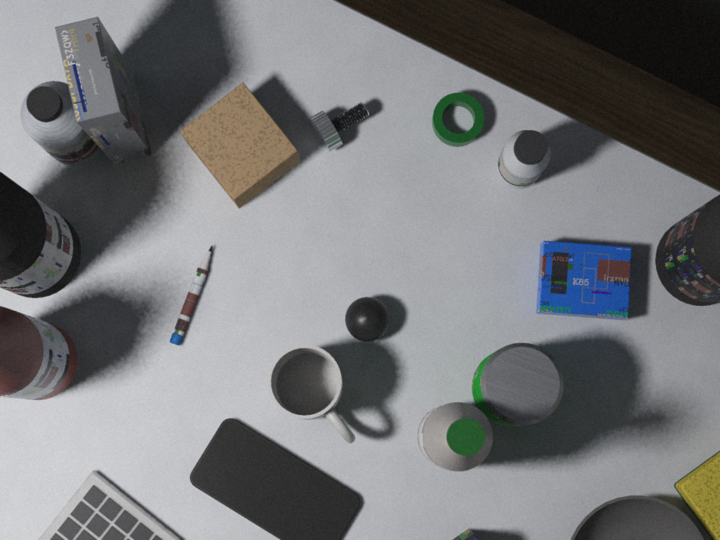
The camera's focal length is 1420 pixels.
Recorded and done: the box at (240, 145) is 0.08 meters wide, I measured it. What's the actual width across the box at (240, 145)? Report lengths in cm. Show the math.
Physical size = 8.0 cm (your figure)
There's nothing to calculate: the width is 8.0 cm.
